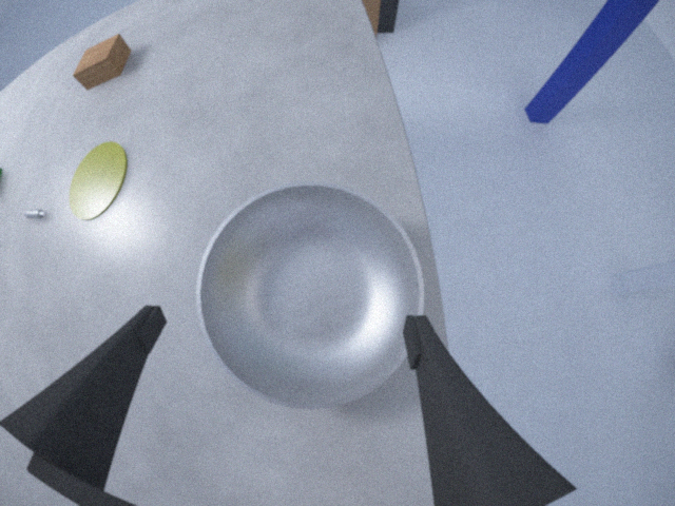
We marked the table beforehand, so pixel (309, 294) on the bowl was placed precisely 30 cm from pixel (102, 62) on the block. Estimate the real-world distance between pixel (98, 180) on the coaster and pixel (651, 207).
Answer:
166.1 cm
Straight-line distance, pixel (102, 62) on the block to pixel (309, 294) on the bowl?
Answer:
30 cm
